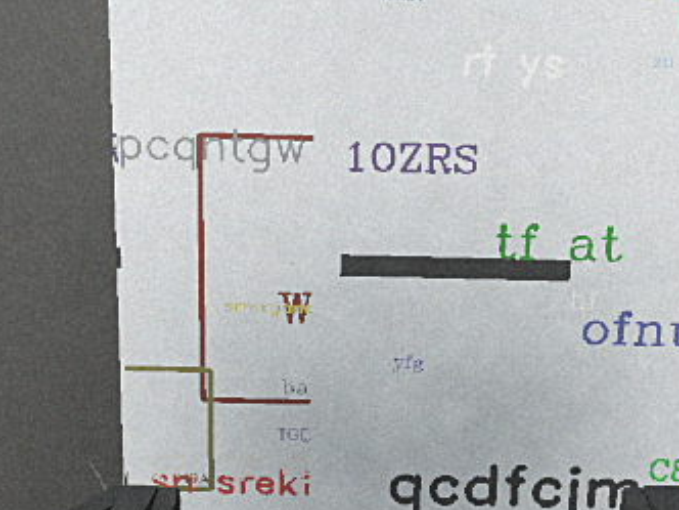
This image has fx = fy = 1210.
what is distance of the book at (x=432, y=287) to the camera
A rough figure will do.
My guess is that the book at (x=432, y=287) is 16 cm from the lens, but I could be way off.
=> 22 cm.
